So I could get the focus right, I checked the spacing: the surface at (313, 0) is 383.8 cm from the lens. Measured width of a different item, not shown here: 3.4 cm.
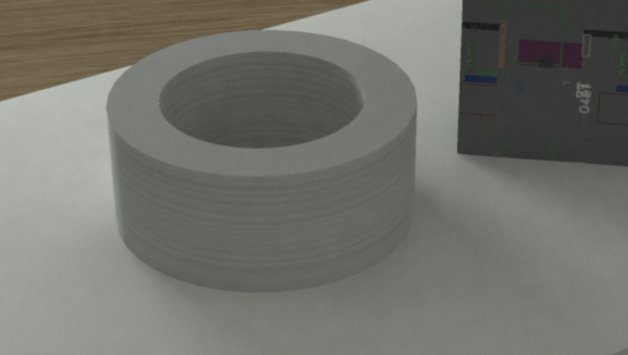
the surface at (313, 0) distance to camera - 383.8 cm.
